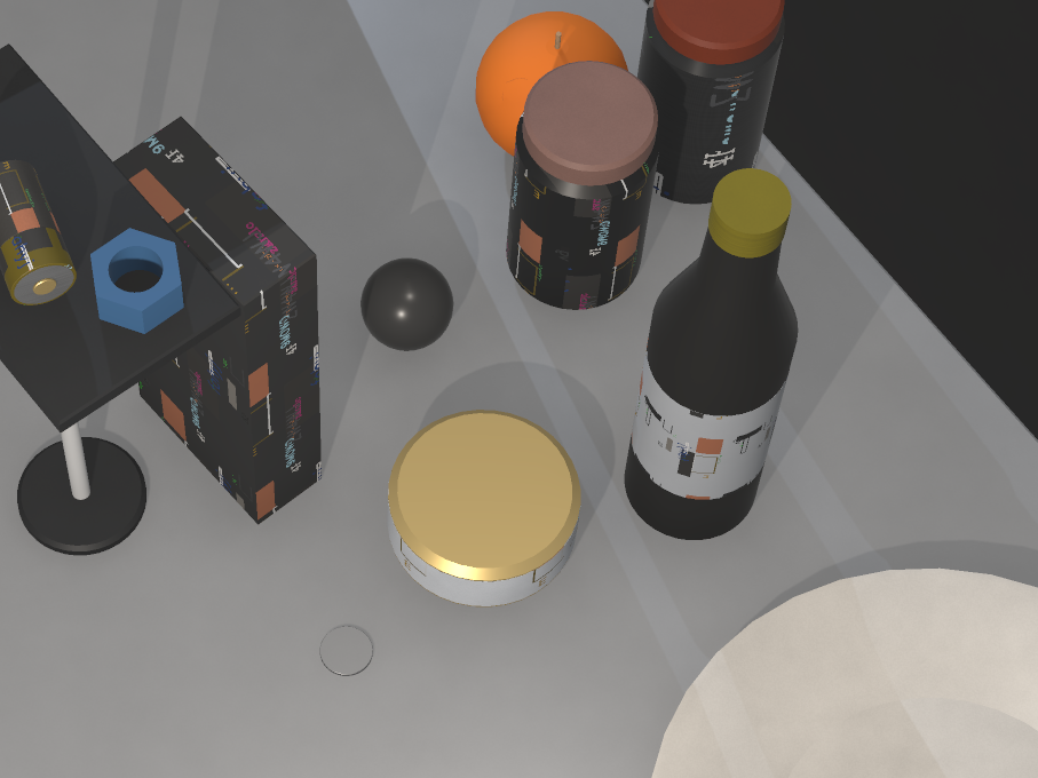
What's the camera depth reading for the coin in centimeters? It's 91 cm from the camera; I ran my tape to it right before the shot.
91
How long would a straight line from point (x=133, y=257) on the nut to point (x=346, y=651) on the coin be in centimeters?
18.2
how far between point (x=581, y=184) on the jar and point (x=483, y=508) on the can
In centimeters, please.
10.5
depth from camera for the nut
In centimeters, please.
78.1
